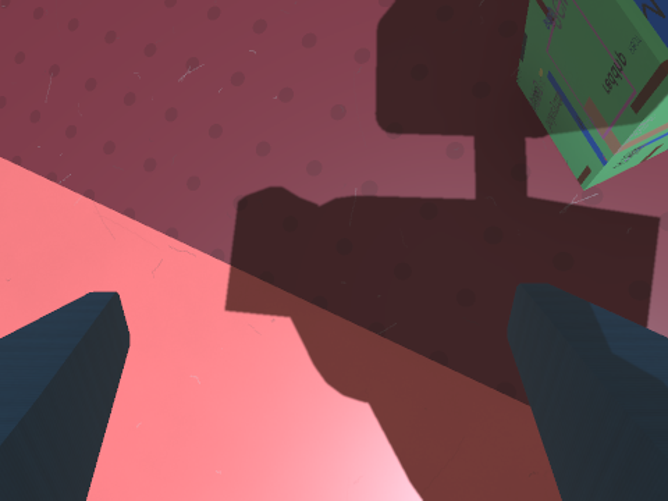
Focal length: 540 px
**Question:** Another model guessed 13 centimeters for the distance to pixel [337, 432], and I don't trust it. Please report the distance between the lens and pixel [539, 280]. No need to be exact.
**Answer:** ~17 centimeters

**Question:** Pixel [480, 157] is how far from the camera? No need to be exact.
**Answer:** ~18 centimeters

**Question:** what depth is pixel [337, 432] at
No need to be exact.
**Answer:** ~19 centimeters

